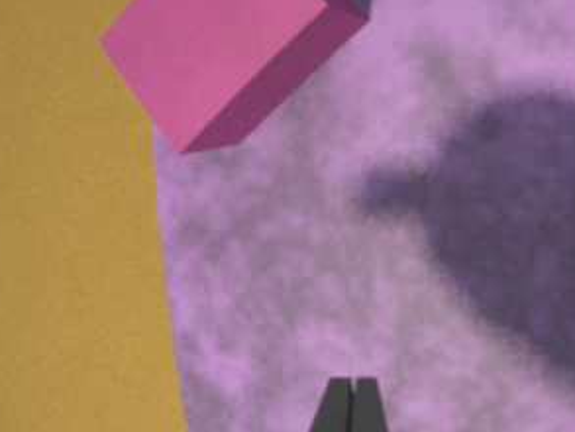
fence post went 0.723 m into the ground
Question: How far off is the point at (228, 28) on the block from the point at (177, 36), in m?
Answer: 0.021 m

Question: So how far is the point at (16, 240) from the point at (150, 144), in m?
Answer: 0.479 m

